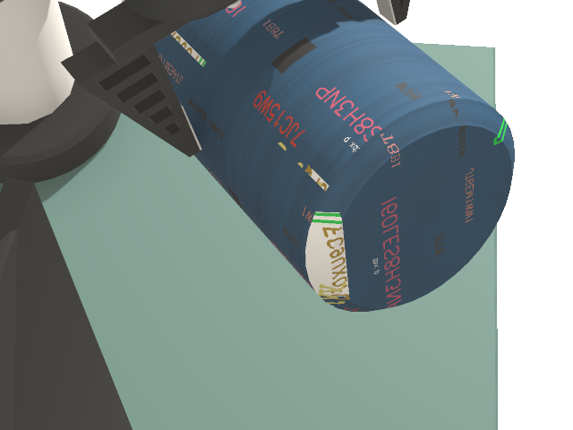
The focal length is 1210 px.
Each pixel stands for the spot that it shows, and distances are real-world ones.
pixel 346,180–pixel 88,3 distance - 1734 mm.
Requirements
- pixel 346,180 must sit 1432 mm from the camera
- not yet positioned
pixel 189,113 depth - 427 mm.
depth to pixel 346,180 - 366 mm.
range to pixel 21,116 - 813 mm.
